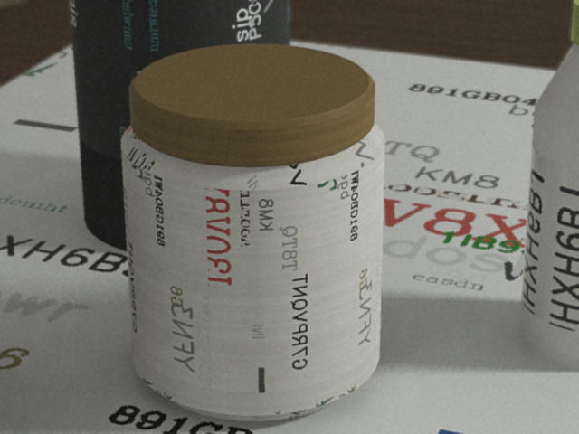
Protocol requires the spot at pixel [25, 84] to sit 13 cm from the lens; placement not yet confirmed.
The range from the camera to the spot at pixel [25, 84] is 78.3 cm.
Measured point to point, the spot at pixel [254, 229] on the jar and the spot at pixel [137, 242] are 4.6 cm apart.
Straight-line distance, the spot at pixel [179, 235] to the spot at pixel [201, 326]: 3.1 cm.
